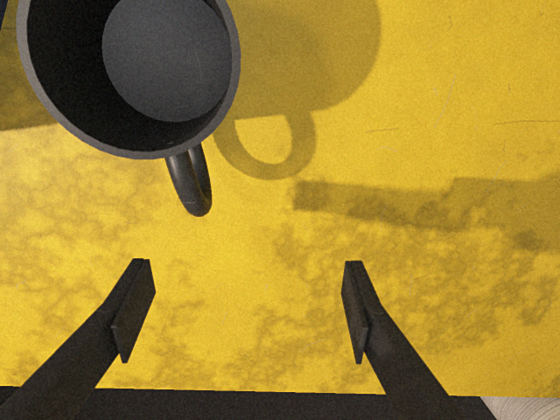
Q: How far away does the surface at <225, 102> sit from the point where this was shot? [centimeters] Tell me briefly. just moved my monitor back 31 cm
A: About 13 cm.
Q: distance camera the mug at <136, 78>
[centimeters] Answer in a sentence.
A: I'd say 19 cm.
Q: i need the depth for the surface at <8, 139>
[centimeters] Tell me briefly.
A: 20 cm, roughly.
